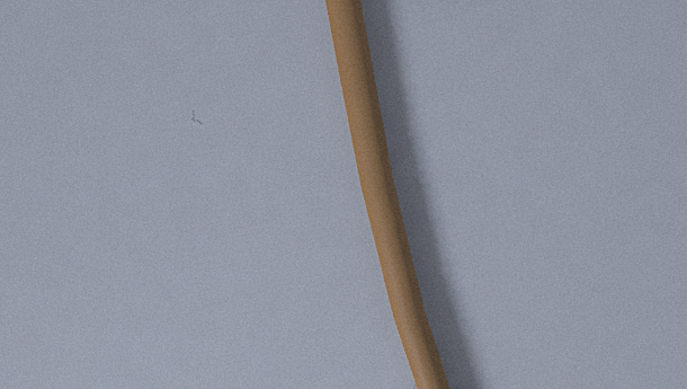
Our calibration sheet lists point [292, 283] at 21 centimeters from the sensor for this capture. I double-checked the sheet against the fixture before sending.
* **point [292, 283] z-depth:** 21 centimeters
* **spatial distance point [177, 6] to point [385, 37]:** 5 centimeters
